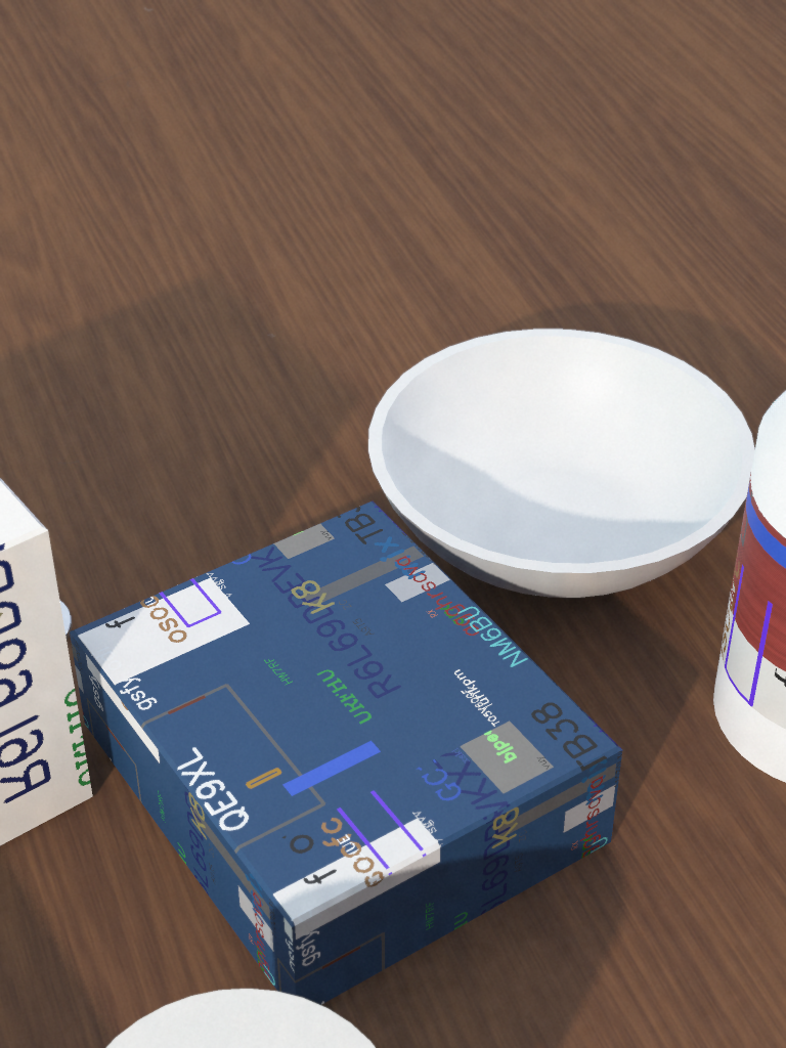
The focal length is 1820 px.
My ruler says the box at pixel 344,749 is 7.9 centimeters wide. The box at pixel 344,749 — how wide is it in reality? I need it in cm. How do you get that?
Real span = 7.9 cm (as stated)
There's nothing to calculate: the width is 7.9 cm.
